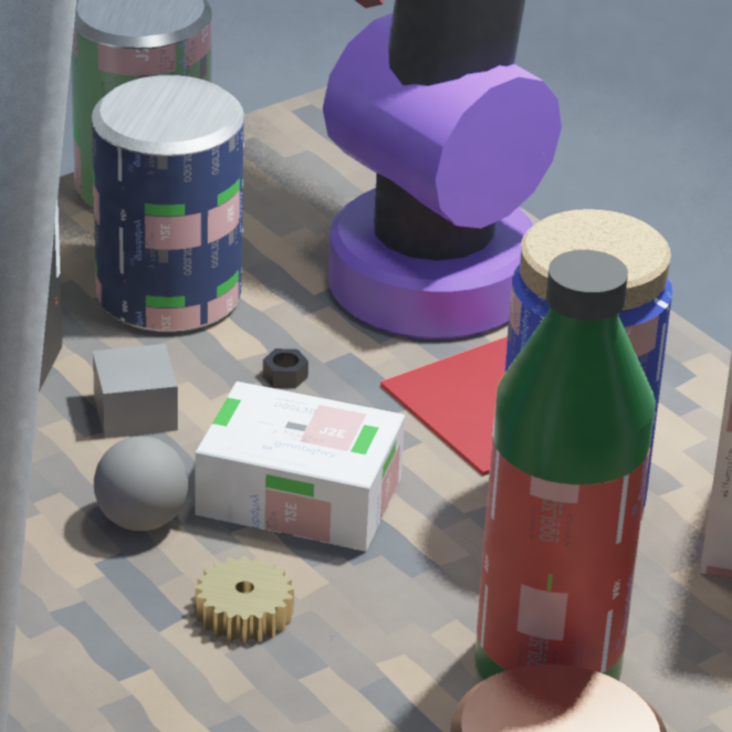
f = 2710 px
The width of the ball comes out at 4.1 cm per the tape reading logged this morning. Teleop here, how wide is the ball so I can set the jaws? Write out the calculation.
Physical size = 4.1 cm, as given
Answer: 4.1 cm
